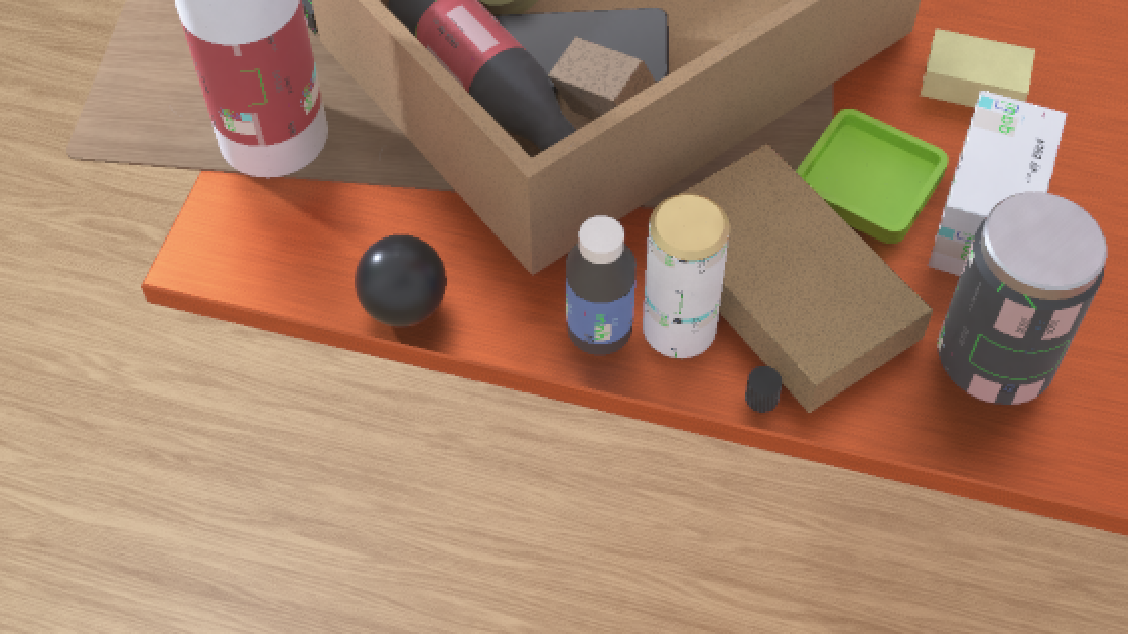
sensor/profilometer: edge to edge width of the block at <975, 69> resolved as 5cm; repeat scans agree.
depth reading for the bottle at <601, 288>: 92cm
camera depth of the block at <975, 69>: 109cm
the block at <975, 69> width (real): 5cm
